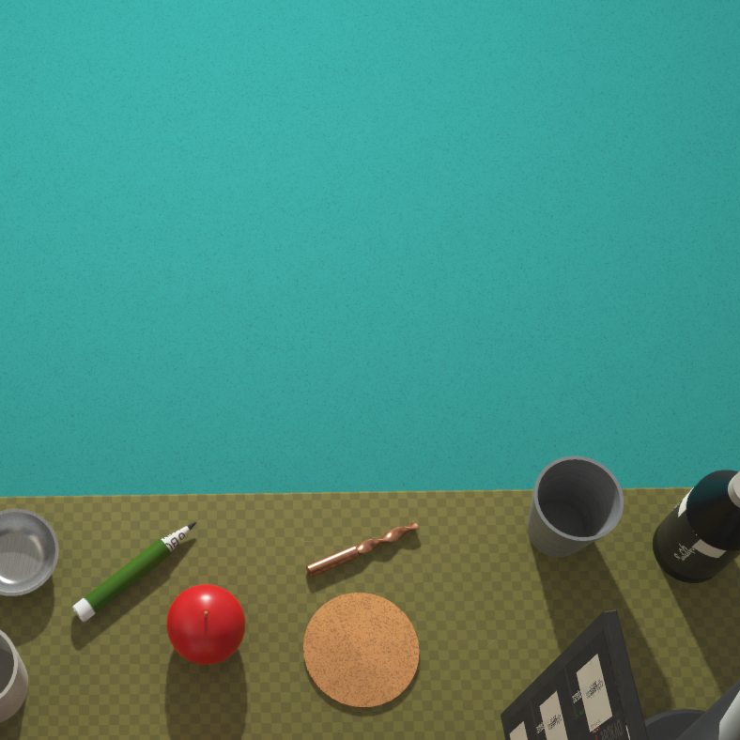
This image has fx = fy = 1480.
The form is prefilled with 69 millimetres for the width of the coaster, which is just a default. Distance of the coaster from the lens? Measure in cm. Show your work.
Physical span ≈ 9.7 cm
Endpoints: (303, 650), (418, 650)
Apparent span = 418 − 303 = 115 px
Depth = focal length × physical span ÷ apparent span = 1480 × 9.7 ÷ 115 = 124.8 cm
